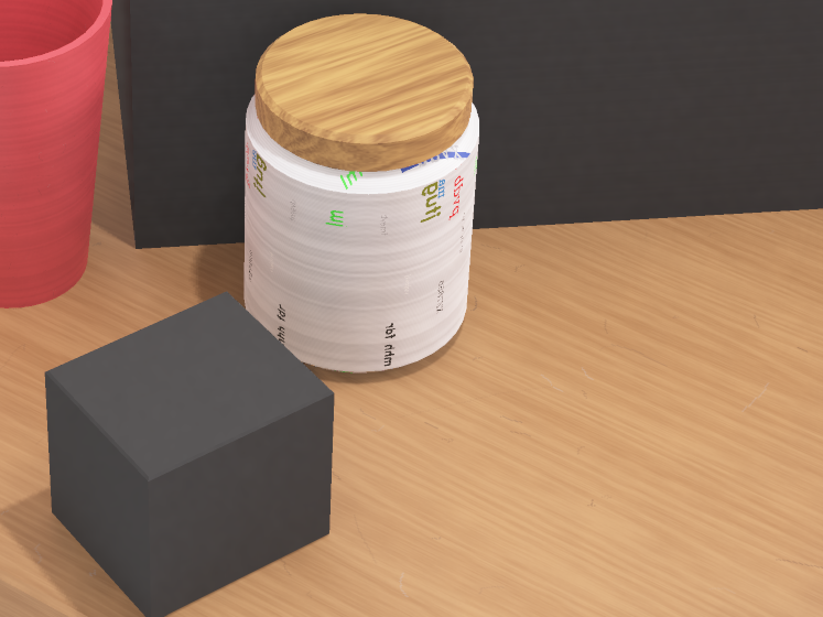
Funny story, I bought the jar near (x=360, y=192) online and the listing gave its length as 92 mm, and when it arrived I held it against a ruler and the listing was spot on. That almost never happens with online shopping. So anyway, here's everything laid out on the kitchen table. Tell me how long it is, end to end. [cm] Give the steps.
Physical size ≈ 9.2 cm, as given
There's nothing to calculate: the length is 9.2 cm.
